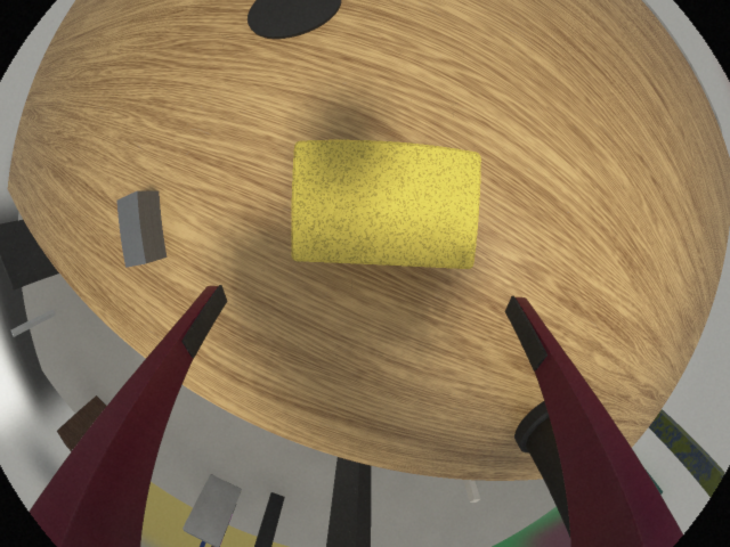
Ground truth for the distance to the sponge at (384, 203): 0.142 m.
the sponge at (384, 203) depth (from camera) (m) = 0.142
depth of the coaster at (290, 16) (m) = 0.134
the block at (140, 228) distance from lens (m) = 0.156
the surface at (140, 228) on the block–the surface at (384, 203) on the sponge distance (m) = 0.201
